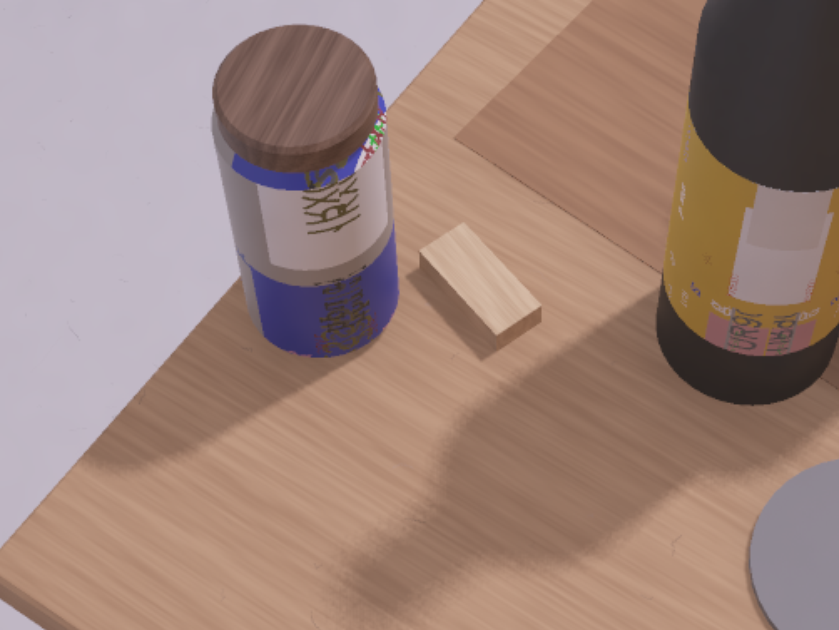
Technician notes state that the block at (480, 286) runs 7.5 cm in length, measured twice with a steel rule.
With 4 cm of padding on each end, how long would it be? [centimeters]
15.5
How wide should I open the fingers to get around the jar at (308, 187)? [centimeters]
8.4
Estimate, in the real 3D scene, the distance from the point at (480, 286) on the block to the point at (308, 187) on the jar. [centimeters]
17.6
